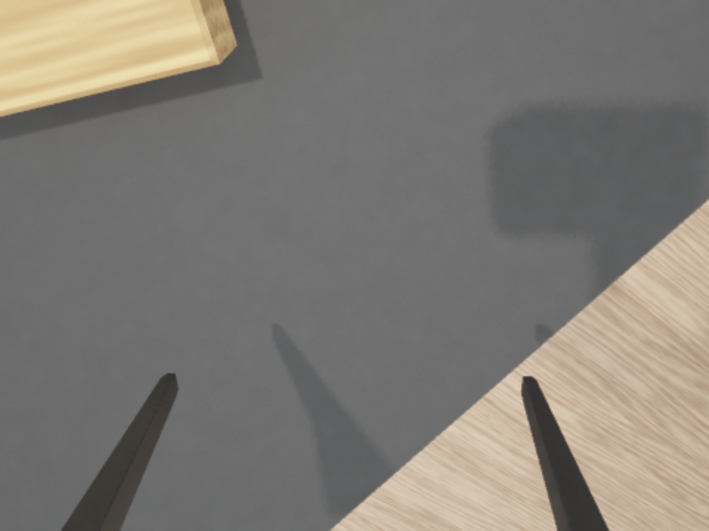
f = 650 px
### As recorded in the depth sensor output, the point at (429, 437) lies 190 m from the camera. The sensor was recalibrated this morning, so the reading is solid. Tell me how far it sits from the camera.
About 193 mm, going by the photo. Is 190 m a typo?

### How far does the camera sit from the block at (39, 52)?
121 mm from the camera.

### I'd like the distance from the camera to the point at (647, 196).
Maybe 154 mm.

